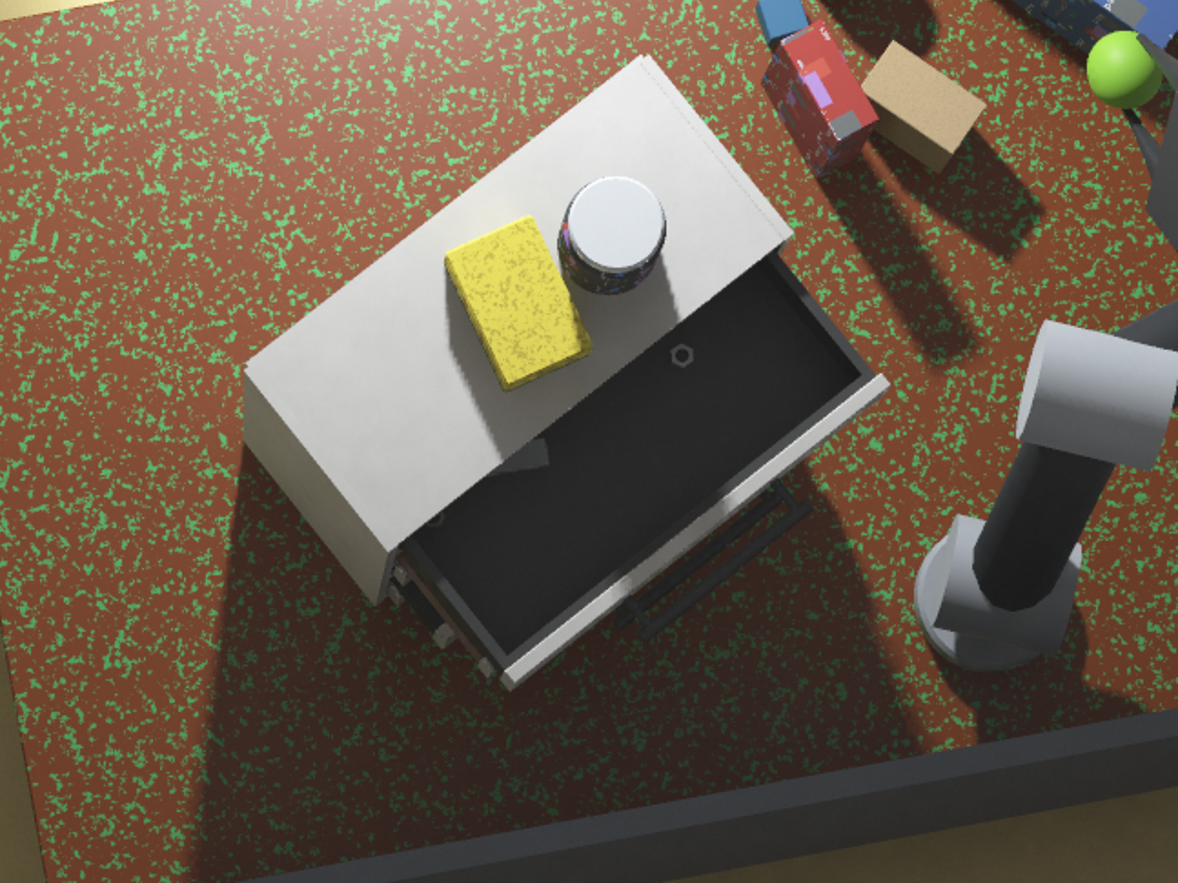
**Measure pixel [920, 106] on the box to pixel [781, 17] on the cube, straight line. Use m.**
Around 0.15 m.

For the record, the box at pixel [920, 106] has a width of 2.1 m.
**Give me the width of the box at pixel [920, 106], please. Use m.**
I think there's been a mix-up: it looks like 0.09 m, not 2.1 m.

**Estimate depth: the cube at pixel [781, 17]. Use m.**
Around 4.71 m.

